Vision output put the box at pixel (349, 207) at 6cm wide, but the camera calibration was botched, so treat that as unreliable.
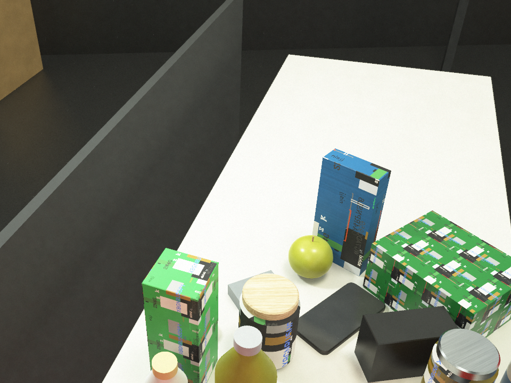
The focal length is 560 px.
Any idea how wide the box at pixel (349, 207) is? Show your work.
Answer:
Depth ≈ 90.4 cm
Edge pixels: (316, 205), (379, 219)
Apparent span = √((379 - 316)² + (219 - 205)²) = 65 px
Real span = depth × apparent span / focal length = 90.4 × 65 / 560 = 10.5 cm
